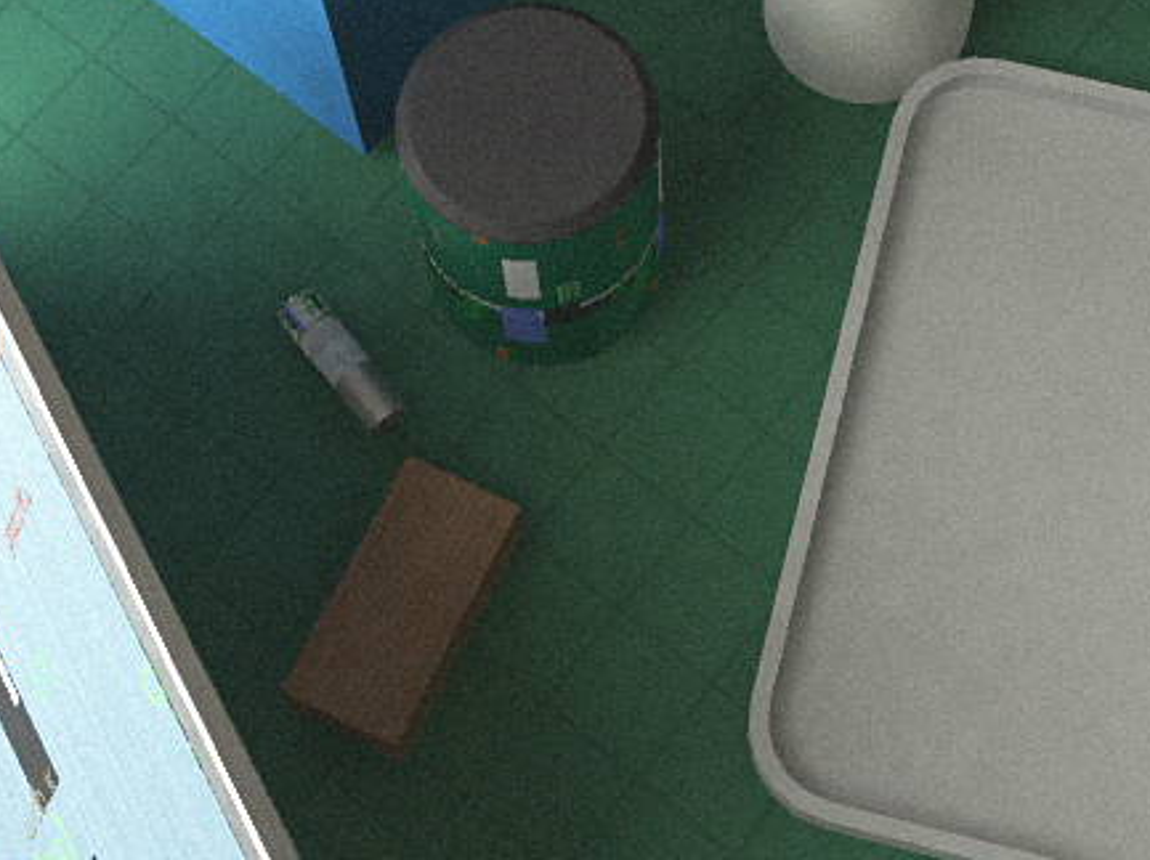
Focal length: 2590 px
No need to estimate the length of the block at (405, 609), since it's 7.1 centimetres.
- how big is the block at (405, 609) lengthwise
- 7.1 centimetres.
